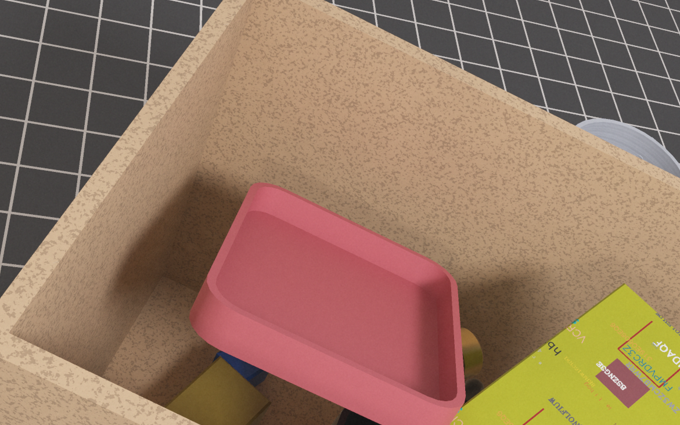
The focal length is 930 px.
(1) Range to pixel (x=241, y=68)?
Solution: The camera is 0.41 metres from pixel (x=241, y=68).
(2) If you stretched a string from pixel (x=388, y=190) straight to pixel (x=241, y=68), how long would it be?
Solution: It comes to 0.09 metres.
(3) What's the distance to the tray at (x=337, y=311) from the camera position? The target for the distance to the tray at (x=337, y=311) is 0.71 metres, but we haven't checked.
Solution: I'd say 0.36 metres.
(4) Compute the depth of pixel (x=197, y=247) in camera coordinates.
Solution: I'd estimate 0.5 metres.
